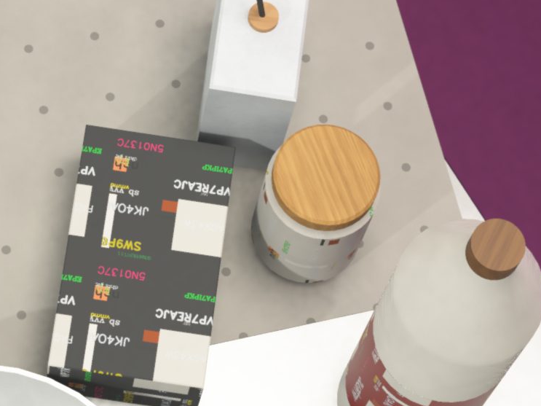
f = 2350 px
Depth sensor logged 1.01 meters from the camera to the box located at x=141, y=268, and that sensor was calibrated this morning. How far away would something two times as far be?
2.02 meters

